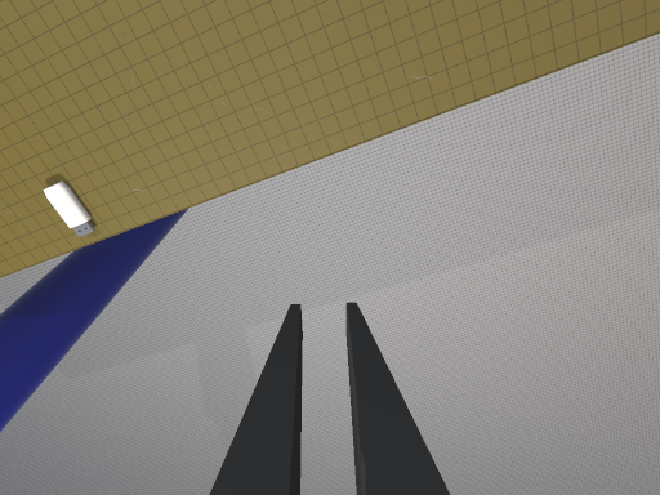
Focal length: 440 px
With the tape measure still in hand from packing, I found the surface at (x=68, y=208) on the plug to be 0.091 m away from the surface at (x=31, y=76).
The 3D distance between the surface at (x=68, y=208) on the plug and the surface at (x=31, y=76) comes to 0.091 m.
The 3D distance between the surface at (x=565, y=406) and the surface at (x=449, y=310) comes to 0.523 m.
